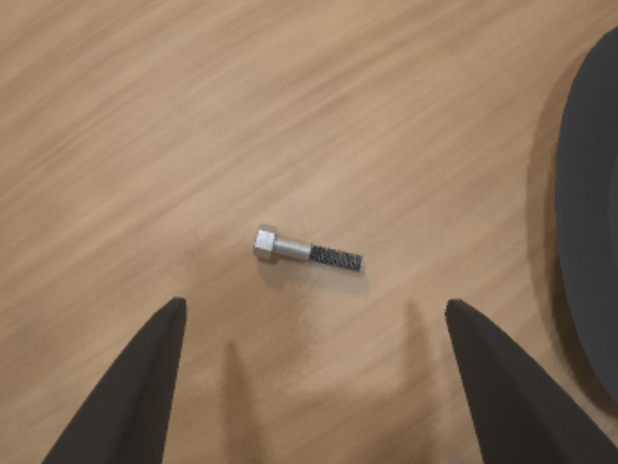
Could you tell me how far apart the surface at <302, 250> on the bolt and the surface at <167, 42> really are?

Approximately 9.2 cm.

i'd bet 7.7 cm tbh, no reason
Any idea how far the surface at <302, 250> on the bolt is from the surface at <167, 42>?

I'd say 9.2 cm.

